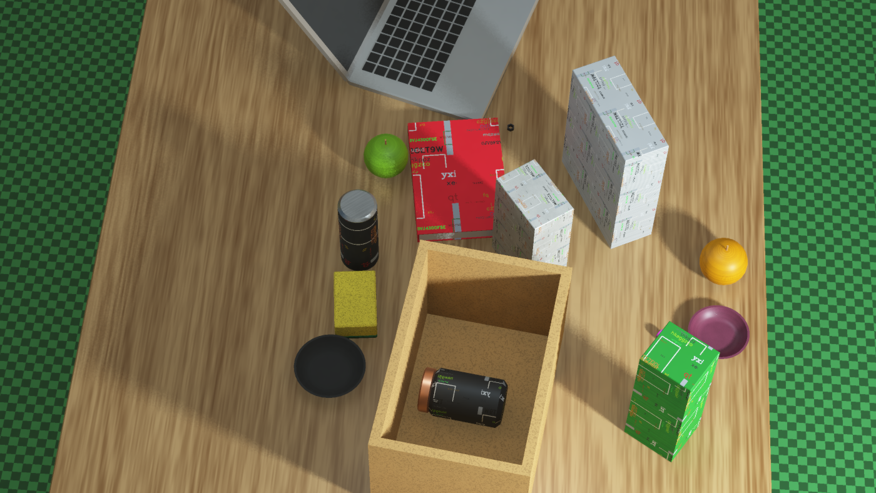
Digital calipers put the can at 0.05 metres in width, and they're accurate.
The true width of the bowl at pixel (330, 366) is 0.09 metres.
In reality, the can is 0.05 metres wide.
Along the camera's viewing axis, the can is 2.39 metres out.
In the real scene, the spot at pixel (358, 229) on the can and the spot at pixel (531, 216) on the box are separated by 0.23 metres, point to point.
